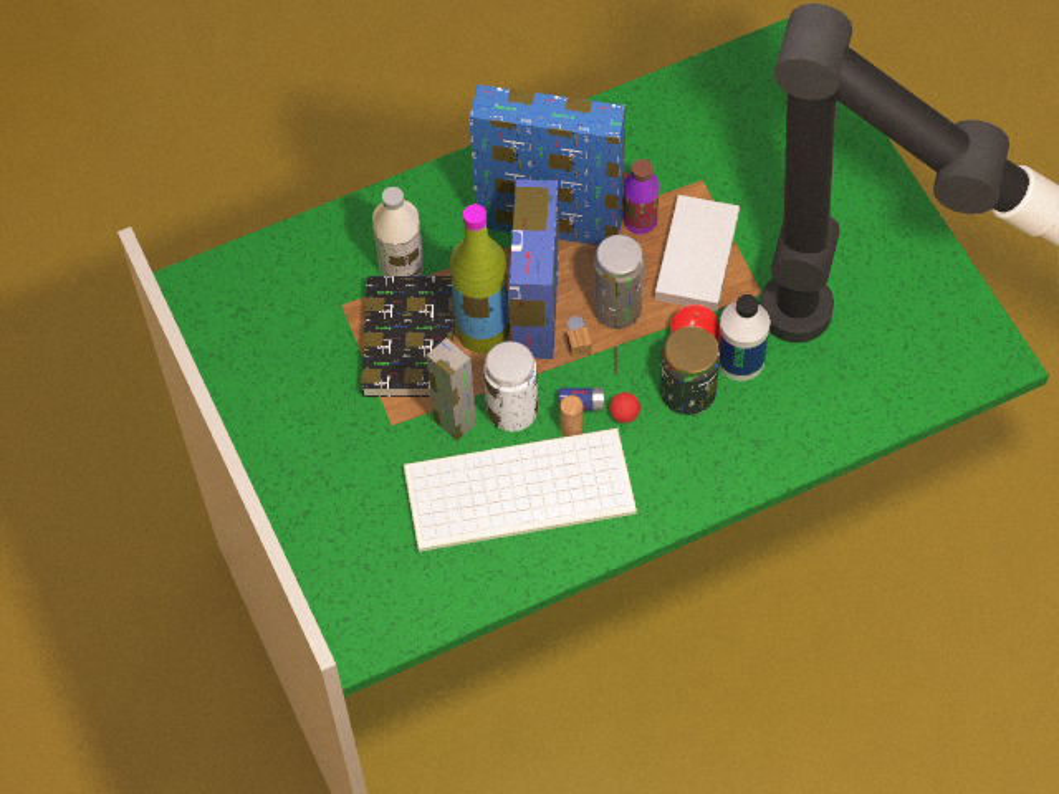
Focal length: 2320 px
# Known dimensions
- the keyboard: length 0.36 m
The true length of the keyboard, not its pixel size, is 0.36 m.
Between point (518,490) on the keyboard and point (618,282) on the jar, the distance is 0.38 m.
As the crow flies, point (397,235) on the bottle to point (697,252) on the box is 0.53 m.
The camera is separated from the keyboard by 3.81 m.
